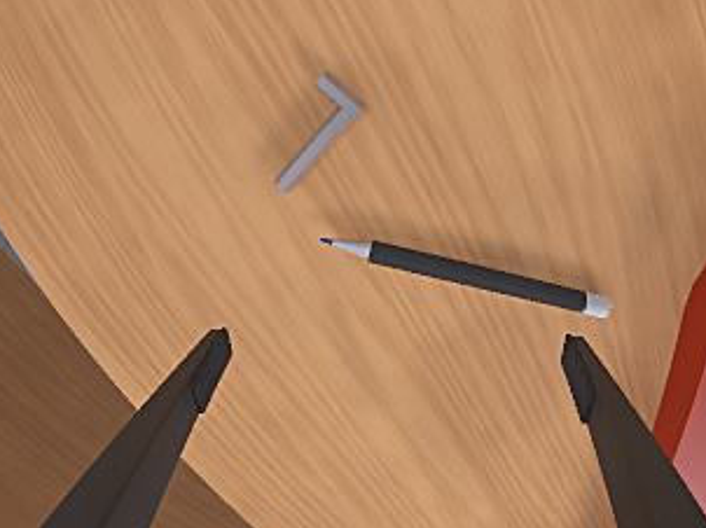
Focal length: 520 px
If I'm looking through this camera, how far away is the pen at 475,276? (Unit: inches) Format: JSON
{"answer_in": 7}
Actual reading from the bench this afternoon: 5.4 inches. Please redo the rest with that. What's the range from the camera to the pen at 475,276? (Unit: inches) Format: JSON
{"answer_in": 5.4}
